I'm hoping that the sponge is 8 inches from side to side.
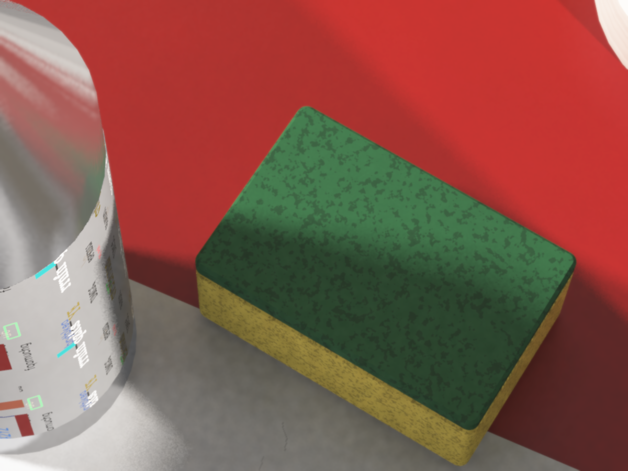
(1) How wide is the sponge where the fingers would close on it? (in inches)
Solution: 3.7 inches.
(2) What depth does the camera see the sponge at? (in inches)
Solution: 23.1 inches.
